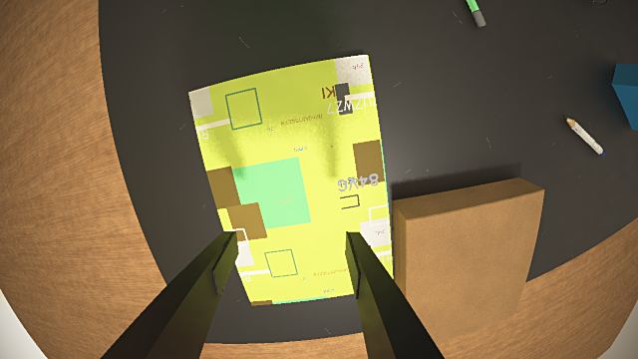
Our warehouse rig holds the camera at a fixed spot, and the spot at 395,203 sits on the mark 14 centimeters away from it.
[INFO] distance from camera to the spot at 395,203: 14 centimeters.
